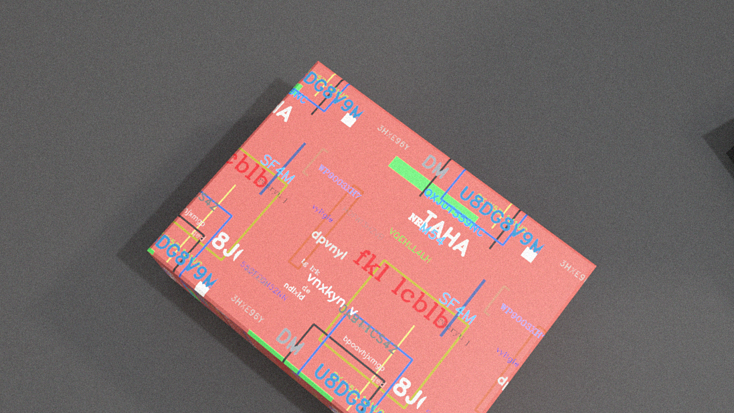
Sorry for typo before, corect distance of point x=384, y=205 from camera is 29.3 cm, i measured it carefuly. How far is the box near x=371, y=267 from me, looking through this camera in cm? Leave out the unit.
28.7
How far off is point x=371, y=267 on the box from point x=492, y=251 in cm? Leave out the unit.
3.7
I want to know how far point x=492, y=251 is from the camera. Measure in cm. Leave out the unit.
28.9
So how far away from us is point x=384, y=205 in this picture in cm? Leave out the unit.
29.3
